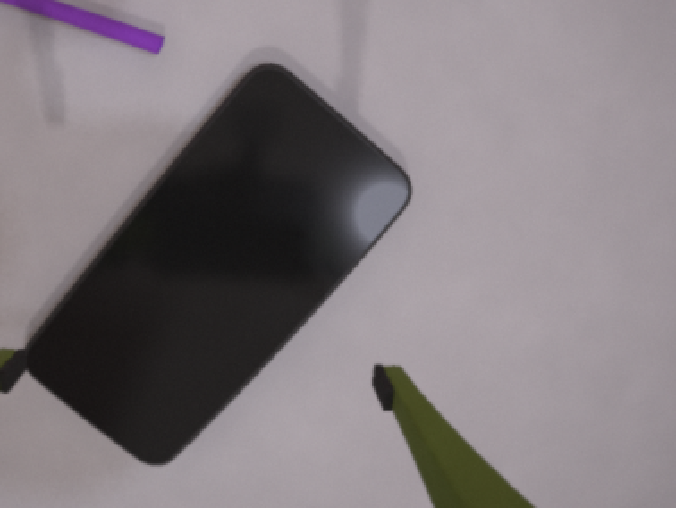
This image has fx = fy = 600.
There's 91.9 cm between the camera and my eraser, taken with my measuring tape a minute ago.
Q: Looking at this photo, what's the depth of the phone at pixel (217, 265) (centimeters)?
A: 19.3
